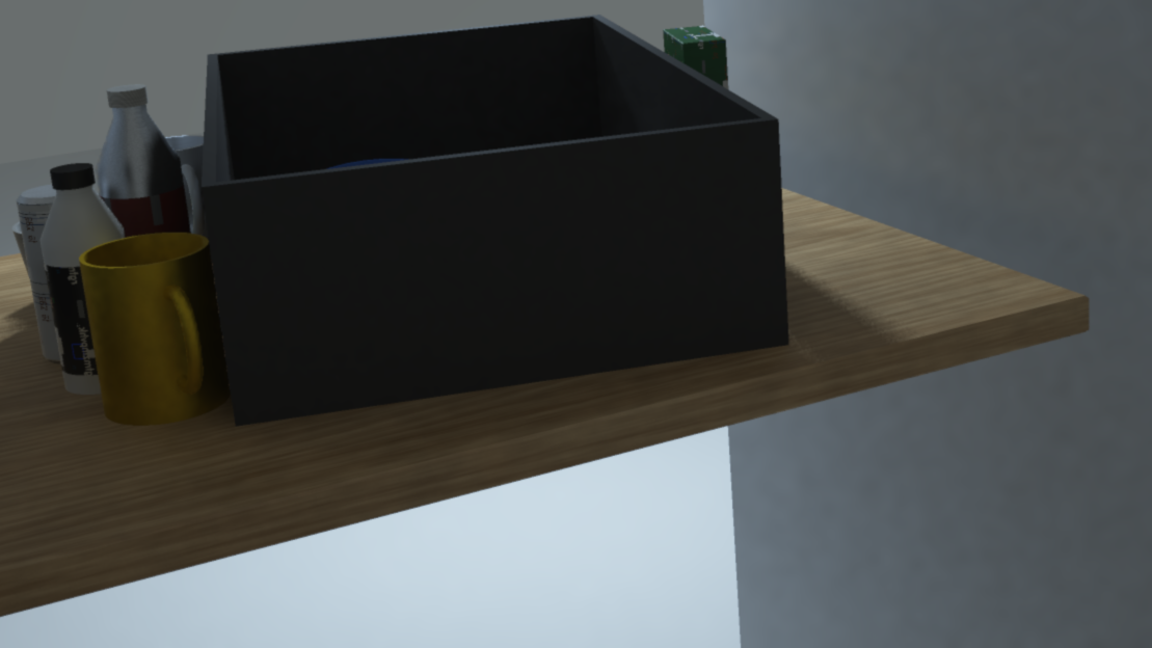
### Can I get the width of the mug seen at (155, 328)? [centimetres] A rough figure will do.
roughly 9 cm

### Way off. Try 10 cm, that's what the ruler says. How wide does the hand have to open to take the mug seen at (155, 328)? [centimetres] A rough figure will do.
10 cm

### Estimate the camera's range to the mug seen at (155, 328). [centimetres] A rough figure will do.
roughly 134 cm

